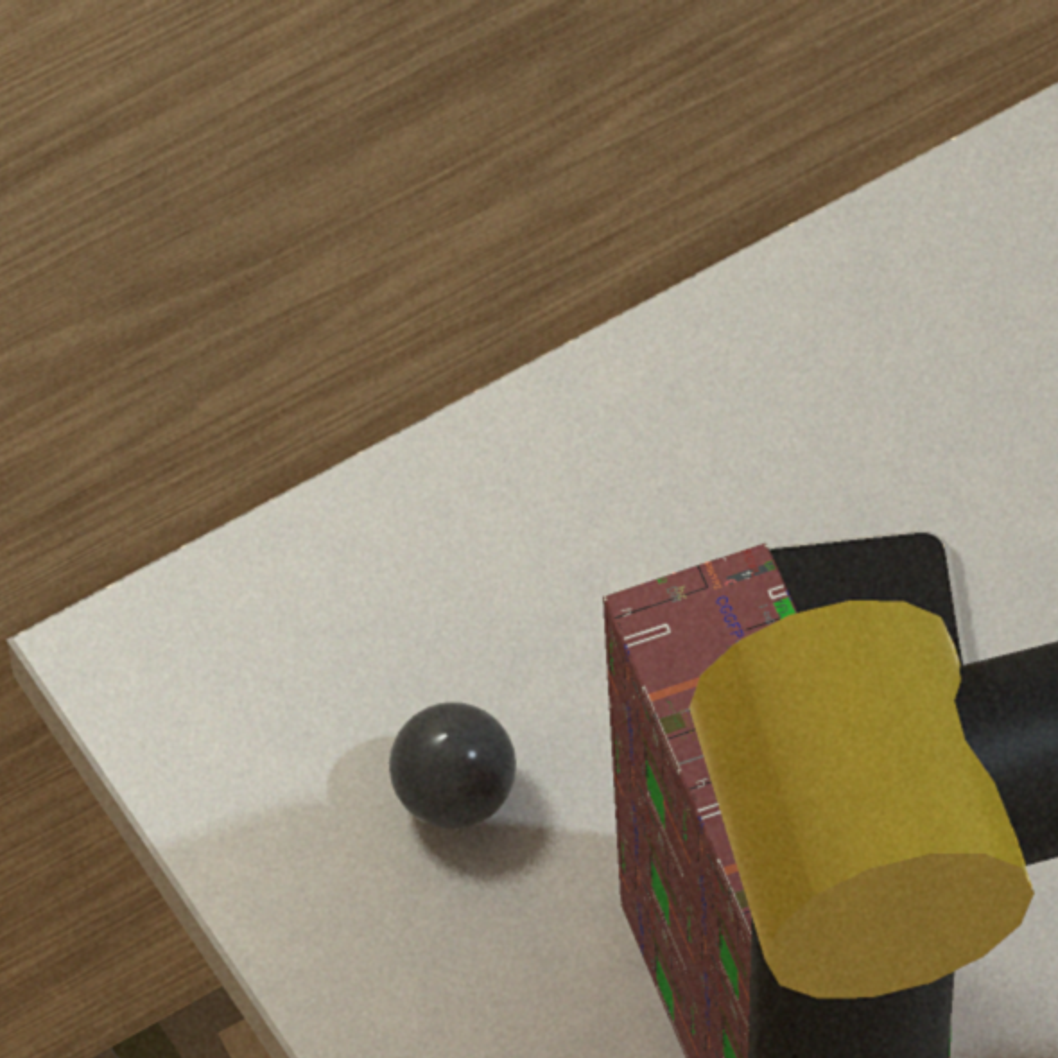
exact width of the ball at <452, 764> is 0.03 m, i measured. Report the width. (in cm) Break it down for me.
Real size ≈ 3.0 cm (from the question)
So the width is 3.0 cm.
